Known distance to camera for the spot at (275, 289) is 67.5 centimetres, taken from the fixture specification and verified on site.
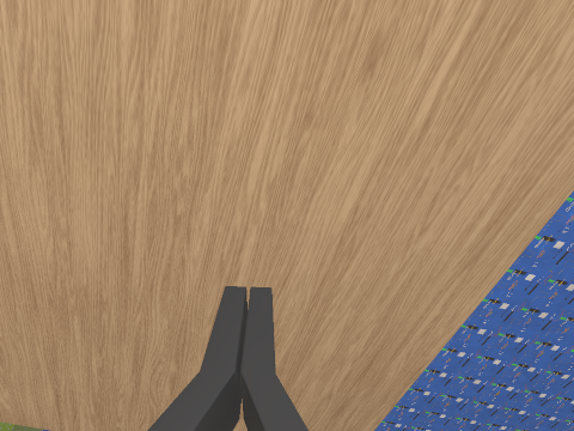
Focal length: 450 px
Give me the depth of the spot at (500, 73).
It's 45.3 centimetres away.
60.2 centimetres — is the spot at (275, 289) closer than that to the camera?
Nope
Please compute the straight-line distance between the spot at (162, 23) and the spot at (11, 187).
I get 31 centimetres.
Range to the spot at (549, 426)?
That's 276.3 centimetres.
